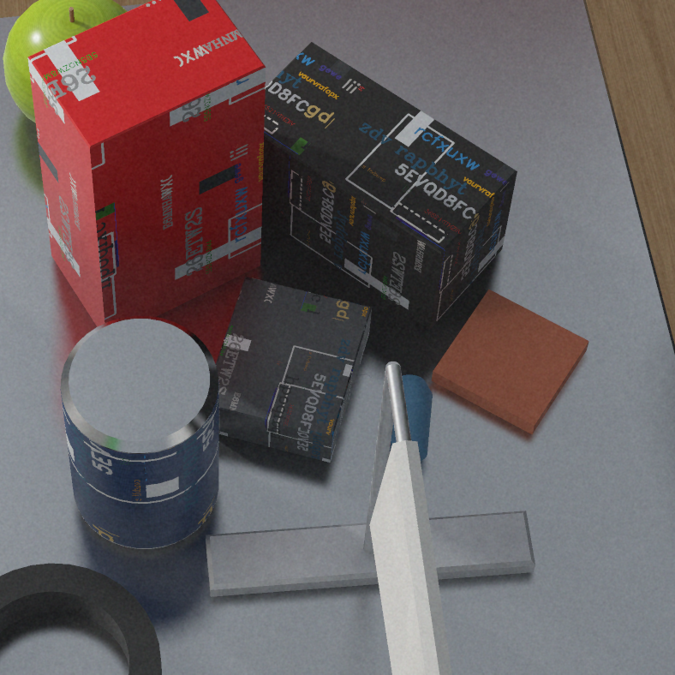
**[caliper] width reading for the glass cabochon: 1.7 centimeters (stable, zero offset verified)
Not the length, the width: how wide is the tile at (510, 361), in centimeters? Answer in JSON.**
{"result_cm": 6}

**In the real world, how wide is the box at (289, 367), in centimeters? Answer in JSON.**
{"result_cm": 7}

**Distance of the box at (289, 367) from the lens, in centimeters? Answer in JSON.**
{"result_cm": 114.6}

